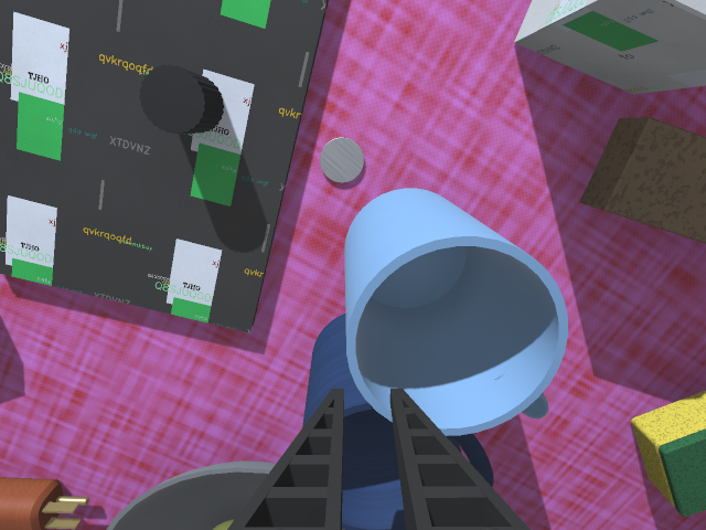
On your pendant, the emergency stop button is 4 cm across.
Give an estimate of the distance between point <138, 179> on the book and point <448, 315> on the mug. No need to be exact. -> Approximately 17 cm.
